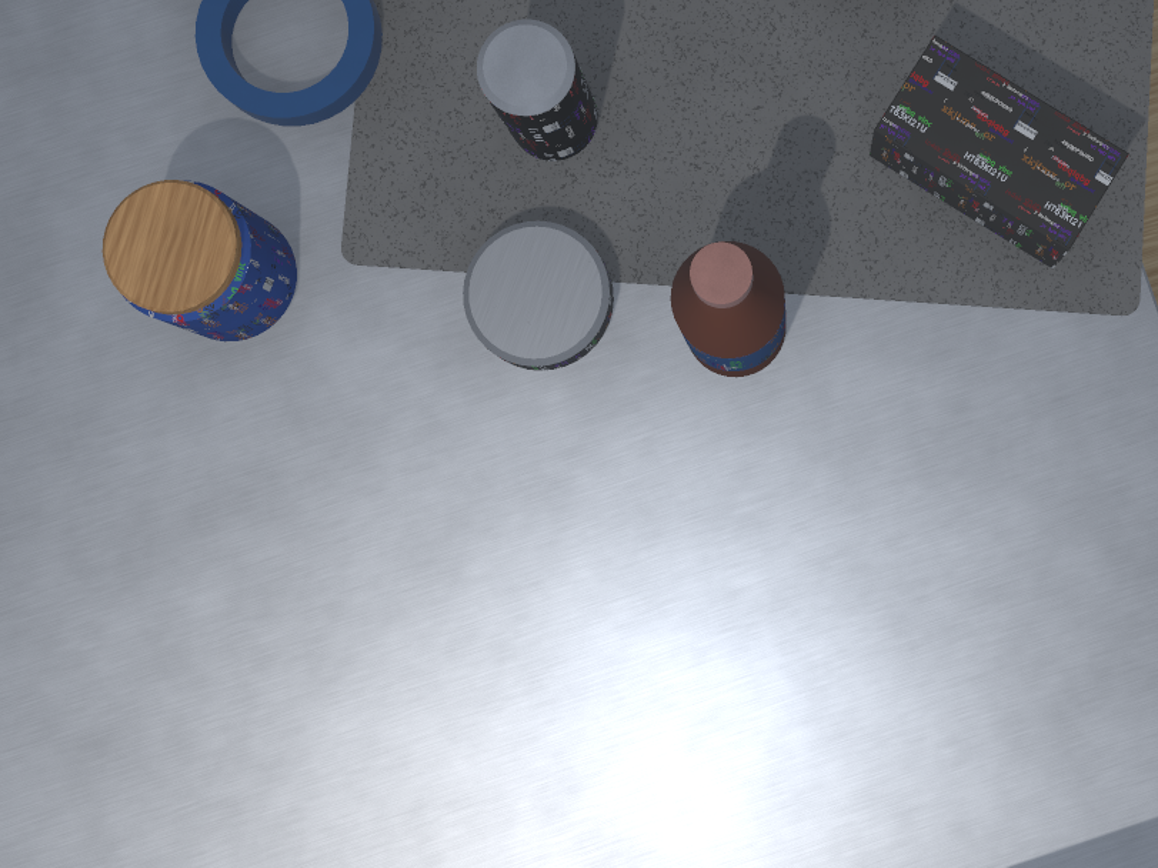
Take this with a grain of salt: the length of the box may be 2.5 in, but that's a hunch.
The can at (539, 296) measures 3.4 in across.
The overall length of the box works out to 5 in.
